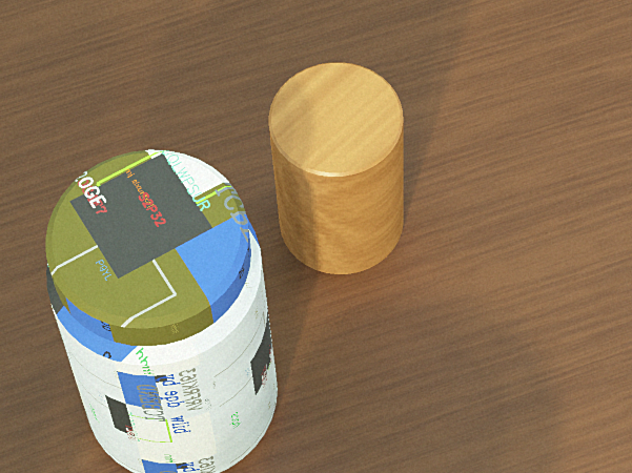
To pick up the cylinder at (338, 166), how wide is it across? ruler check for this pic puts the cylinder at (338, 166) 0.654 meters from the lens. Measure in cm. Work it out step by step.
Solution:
Depth ≈ 65.4 cm (as stated)
Edges: (273, 169), (403, 166)
Size in pixels = √((403 − 273)² + (169 − 166)²) = 130 px
Focal length ≈ 2120 px
Real size = depth × size in pixels ÷ focal length = 65.4 × 130 ÷ 2120 = 4.0 cm
